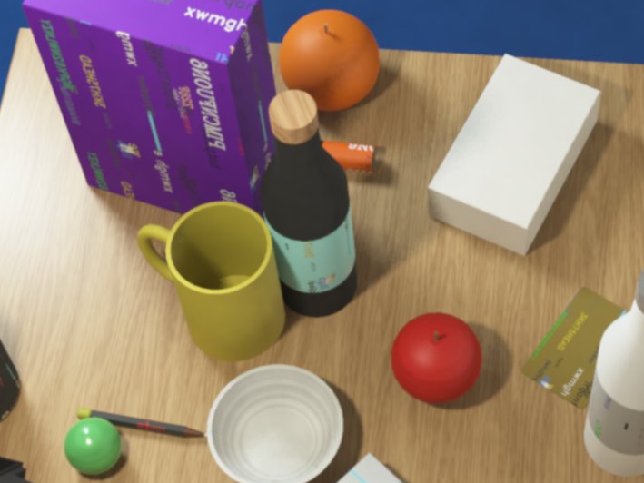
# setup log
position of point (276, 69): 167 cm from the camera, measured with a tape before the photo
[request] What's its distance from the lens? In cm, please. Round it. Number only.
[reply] 167
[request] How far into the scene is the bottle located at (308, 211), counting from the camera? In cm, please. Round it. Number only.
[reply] 137
